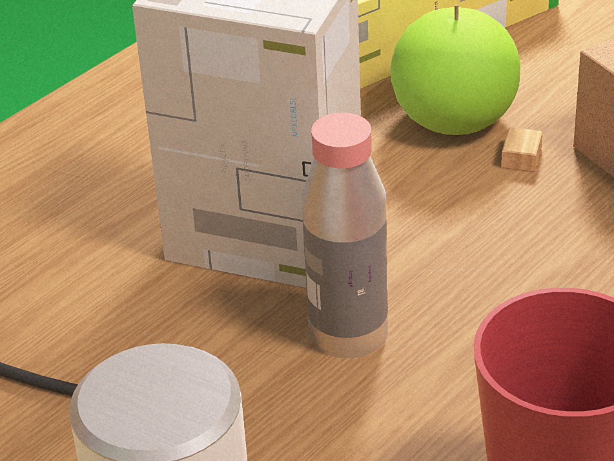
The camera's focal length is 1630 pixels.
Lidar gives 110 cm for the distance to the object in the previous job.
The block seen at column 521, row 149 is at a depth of 101 cm.
